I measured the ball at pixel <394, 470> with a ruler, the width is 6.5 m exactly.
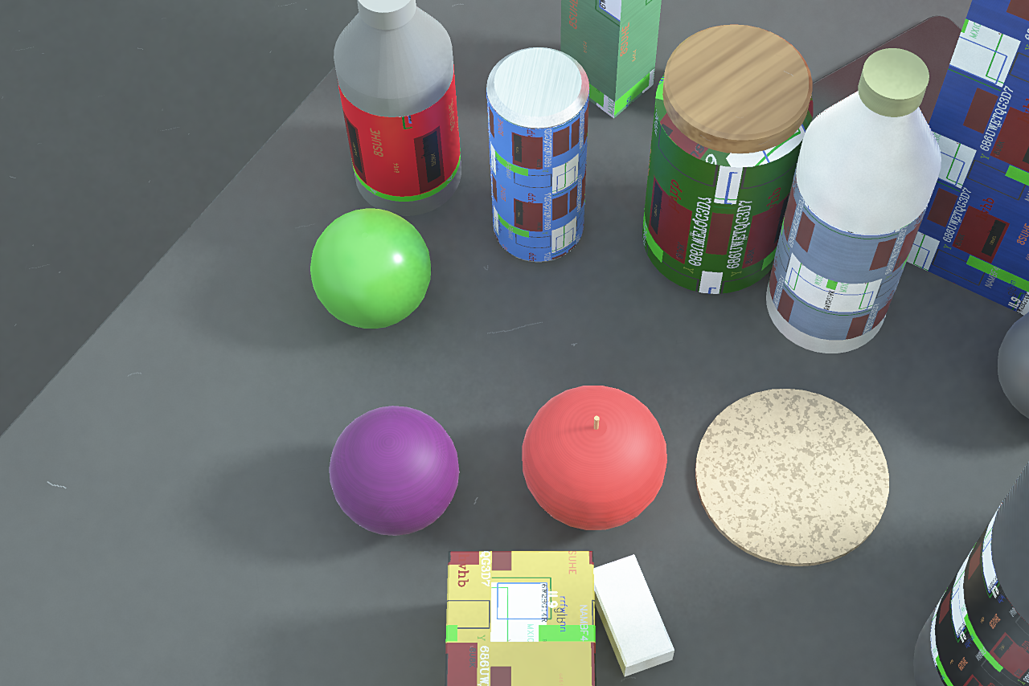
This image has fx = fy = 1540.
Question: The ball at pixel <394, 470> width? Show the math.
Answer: 6.5 m can't be right, so I'll go by the picture.
Distance: about 78.0 cm
Edge pixels: (332, 491), (455, 450)
Size in the image = sqrt((455 - 332)^2 + (491 - 450)^2) = 130 px
Real size = distance * size in the image / focal length = 78.0 * 130 / 1540 = 6.6 cm
